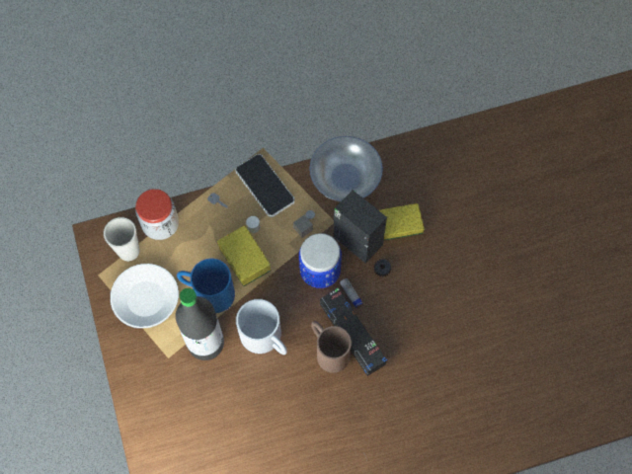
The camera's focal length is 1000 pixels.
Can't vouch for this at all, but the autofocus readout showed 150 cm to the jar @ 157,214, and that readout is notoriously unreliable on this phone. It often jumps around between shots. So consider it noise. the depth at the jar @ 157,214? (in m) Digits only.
2.07

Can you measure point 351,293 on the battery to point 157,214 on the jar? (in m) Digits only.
0.43

